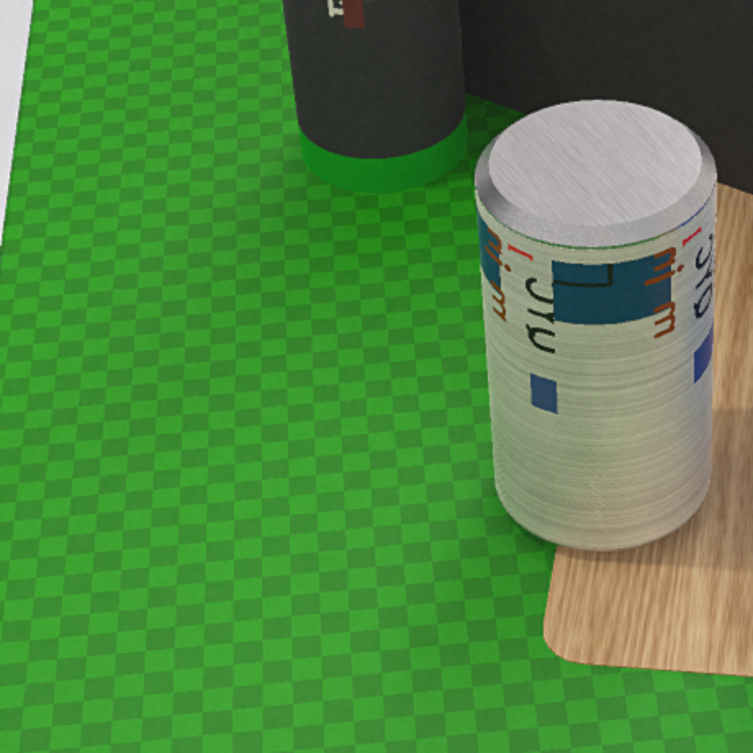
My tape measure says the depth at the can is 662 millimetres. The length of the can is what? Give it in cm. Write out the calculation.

Distance = 66.2 cm (as stated)
Edges: (595, 100), (595, 550)
Apparent size = 550 - 100 = 450 px
Focal length ≈ 2300 px
True size = distance · apparent size / focal length = 66.2 · 450 / 2300 = 13.0 cm
